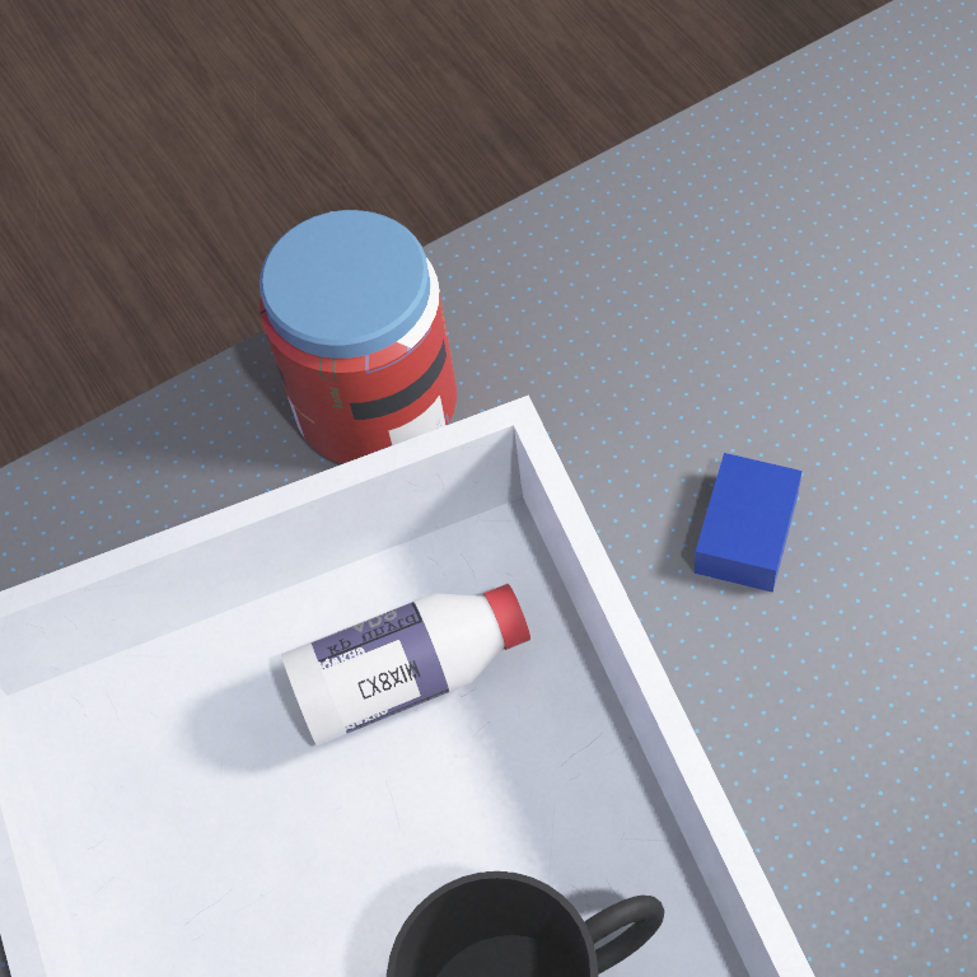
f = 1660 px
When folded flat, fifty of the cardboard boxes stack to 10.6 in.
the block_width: 1.7 in.
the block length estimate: 2.5 in.
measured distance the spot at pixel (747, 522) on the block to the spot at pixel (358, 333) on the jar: 8.5 in.
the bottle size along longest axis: 4.4 in.
